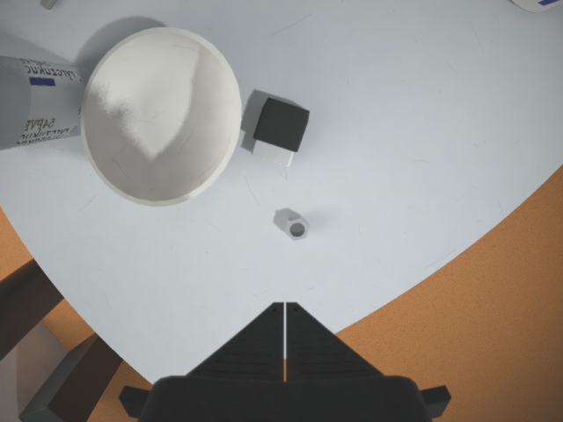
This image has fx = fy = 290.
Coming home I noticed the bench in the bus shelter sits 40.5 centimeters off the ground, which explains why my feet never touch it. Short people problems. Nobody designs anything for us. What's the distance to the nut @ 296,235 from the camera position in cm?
17.5
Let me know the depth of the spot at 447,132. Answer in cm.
15.7
